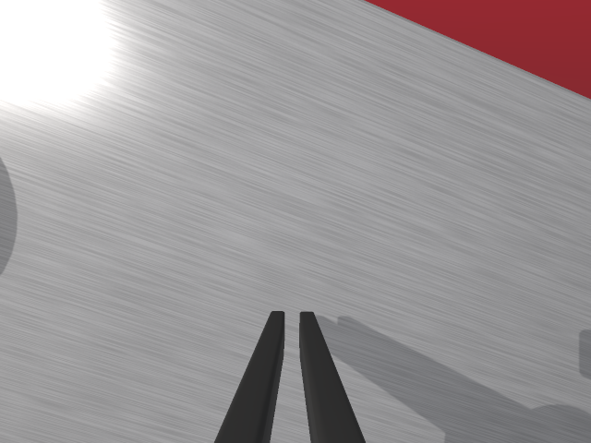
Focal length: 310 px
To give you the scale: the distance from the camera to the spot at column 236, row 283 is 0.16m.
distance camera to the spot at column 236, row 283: 0.16m.
